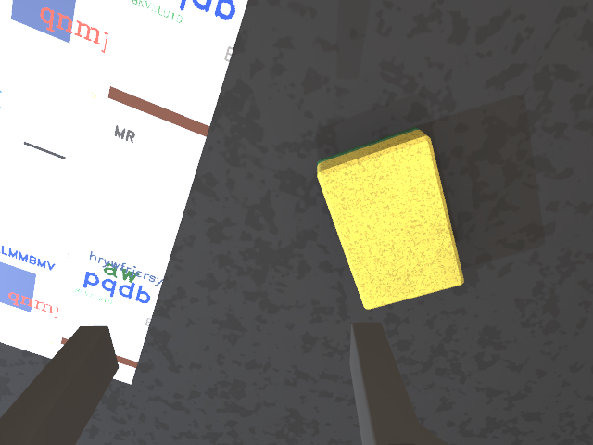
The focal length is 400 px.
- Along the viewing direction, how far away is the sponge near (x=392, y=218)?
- Around 8.1 in
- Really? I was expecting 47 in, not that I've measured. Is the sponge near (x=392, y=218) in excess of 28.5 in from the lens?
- Nope
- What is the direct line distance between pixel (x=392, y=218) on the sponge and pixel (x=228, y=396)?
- Around 7.5 in
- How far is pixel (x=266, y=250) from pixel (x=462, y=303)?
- Around 5.1 in
